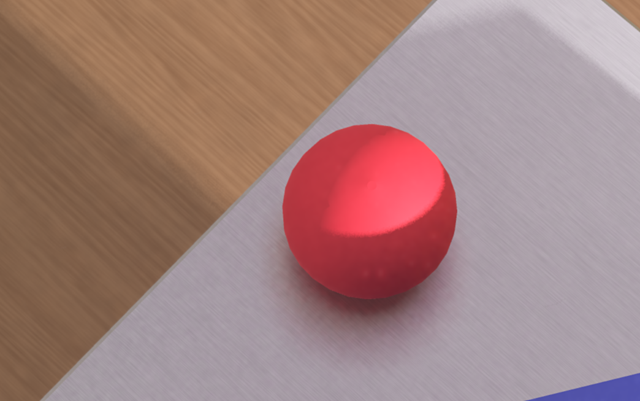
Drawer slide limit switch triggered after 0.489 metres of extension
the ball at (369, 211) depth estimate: 0.793 metres.
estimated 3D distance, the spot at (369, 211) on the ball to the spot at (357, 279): 0.029 metres.
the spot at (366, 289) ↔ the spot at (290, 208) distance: 0.043 metres.
